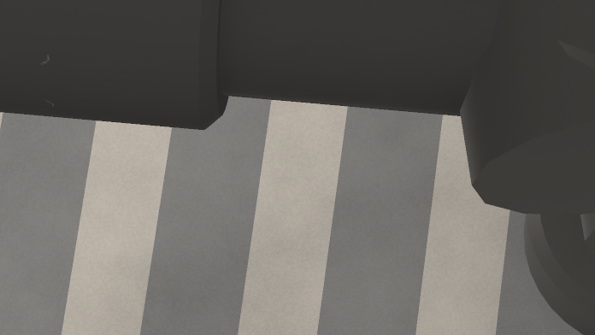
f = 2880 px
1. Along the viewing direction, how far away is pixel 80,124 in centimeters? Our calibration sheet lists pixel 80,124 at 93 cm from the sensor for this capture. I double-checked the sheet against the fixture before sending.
93 cm.
